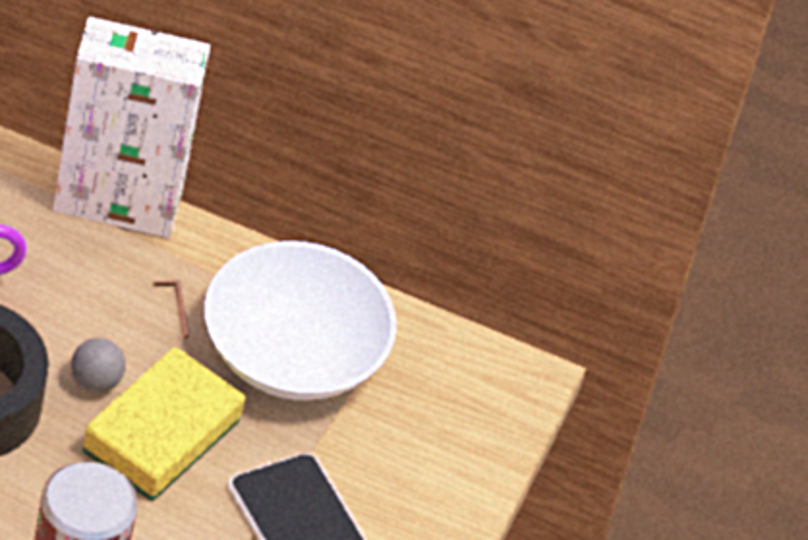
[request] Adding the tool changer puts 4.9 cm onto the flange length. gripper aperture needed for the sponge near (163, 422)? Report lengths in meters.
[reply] about 0.07 metres
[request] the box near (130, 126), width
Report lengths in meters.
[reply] about 0.09 metres
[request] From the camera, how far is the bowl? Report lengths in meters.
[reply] about 3.78 metres
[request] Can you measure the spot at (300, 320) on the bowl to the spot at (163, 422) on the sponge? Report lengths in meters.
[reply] about 0.16 metres
